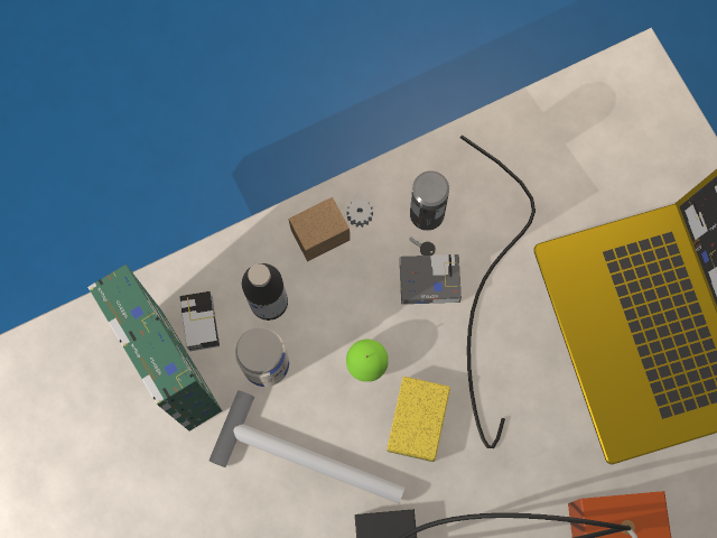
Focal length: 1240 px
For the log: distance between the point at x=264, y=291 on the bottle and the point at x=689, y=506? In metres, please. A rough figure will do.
~0.7 m.
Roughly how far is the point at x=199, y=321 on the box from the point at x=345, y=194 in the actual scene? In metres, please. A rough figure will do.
~0.3 m.
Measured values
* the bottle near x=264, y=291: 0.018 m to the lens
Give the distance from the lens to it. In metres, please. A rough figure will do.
That 0.018 m doesn't fit this picture. I'd estimate 1.7 m.
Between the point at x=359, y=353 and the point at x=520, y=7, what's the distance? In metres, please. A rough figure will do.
~1.4 m.
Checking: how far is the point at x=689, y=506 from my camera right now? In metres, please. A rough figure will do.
~1.8 m.
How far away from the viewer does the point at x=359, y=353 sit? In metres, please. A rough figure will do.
~1.8 m.
